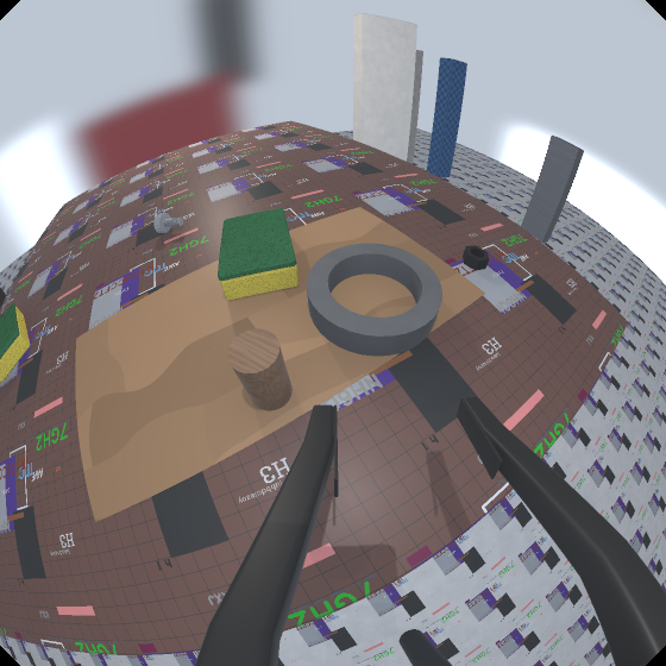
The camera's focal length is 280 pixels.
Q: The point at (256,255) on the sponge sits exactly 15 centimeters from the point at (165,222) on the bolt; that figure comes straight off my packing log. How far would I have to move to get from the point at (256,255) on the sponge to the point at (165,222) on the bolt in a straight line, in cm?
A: The point at (256,255) on the sponge and the point at (165,222) on the bolt are 15 centimeters apart.
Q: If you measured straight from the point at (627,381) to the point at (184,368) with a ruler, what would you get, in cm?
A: Measured point to point, the point at (627,381) and the point at (184,368) are 166 centimeters apart.
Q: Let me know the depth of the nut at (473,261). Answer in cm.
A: The camera is separated from the nut at (473,261) by 20 centimeters.
